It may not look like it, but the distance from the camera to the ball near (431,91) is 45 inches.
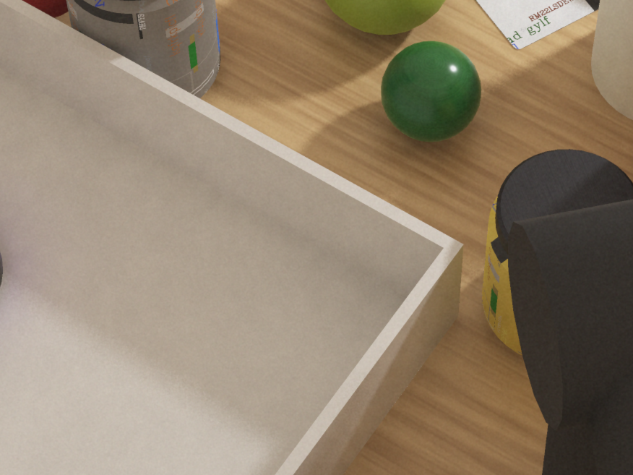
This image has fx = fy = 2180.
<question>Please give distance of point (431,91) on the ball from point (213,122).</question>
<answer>4.7 inches</answer>
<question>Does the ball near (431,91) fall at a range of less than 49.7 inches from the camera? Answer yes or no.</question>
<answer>Yes</answer>
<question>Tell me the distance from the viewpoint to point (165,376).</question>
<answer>43.7 inches</answer>
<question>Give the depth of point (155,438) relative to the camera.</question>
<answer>43 inches</answer>
